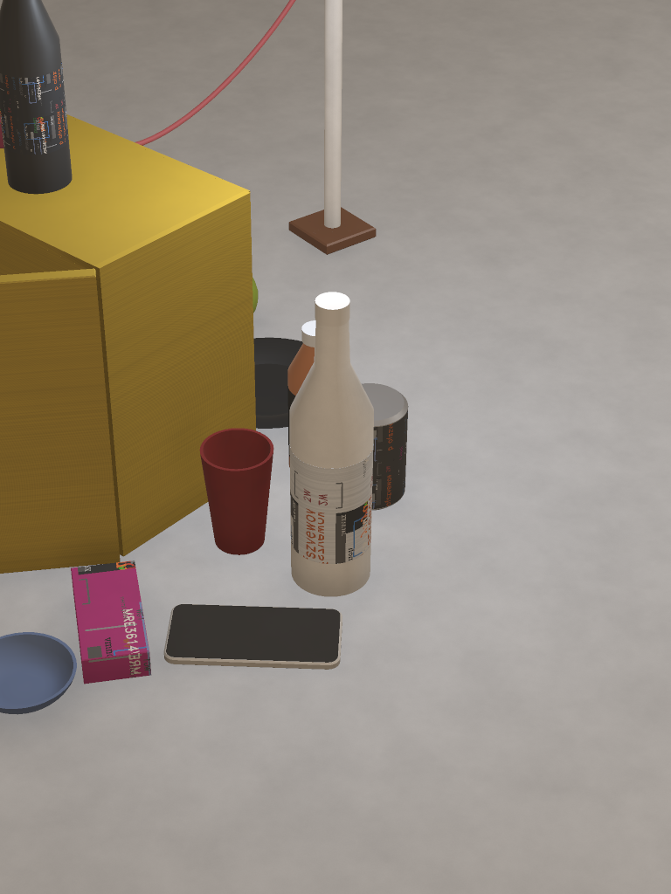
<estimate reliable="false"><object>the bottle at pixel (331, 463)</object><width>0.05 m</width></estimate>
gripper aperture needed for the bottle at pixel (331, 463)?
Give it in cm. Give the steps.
Distance ≈ 154.8 cm
Opposite edges: (290, 444), (372, 444)
Apparent size = 372 − 290 = 82 px
Focal length ≈ 1720 px
Real size = distance × apparent size ÷ focal length = 154.8 × 82 ÷ 1720 = 7.4 cm
